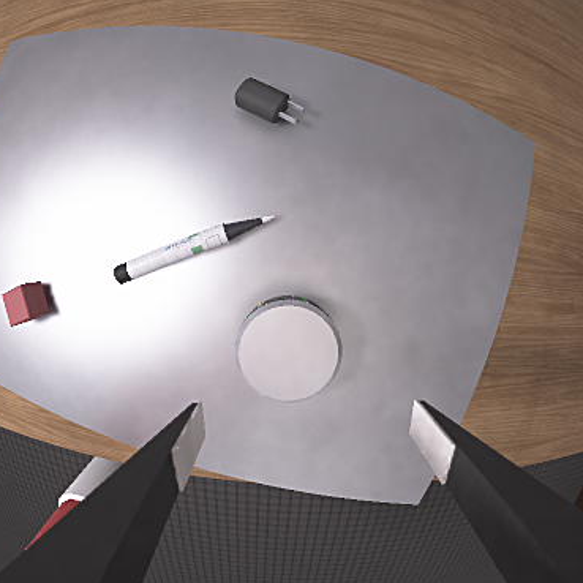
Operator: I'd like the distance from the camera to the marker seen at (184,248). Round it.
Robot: Approx. 26 cm
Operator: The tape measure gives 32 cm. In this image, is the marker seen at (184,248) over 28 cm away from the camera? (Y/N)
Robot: Y
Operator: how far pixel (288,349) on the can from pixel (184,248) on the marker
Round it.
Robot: Approx. 14 cm
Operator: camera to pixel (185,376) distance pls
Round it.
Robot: Approx. 36 cm
